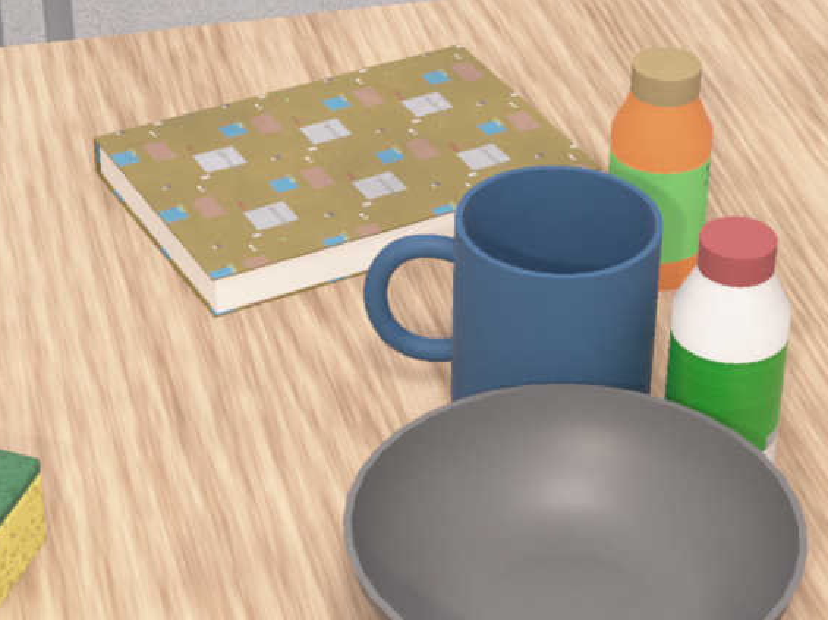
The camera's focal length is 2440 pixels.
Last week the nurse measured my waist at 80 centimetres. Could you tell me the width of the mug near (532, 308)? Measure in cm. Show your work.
Distance ≈ 98.1 cm
Endpoints: (363, 287), (658, 278)
Span in pixels = sqrt((658 - 363)^2 + (287 - 278)^2) = 295 px
Real span = distance * span in pixels / focal length = 98.1 * 295 / 2440 = 11.9 cm
